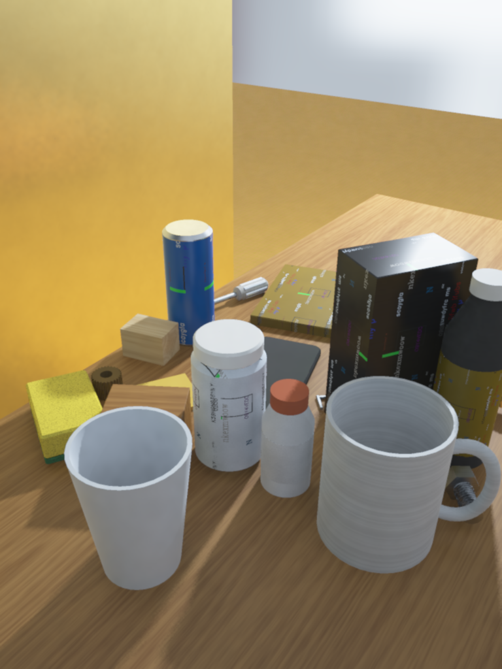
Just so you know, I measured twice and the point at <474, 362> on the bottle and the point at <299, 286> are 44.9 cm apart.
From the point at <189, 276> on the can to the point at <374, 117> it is 544.8 cm.
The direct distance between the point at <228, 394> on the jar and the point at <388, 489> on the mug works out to 18.3 cm.
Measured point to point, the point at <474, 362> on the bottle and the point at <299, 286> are 44.9 cm apart.
